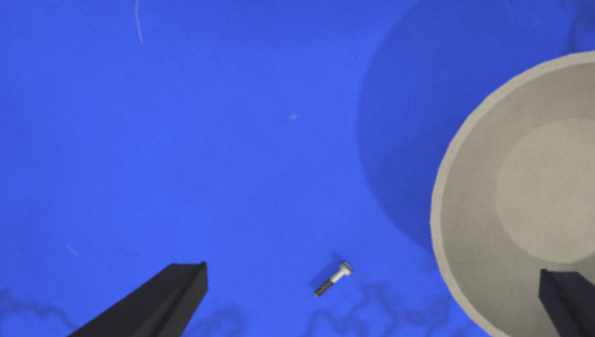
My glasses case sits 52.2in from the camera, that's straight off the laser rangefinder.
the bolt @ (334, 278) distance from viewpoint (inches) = 9
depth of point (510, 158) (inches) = 8.3
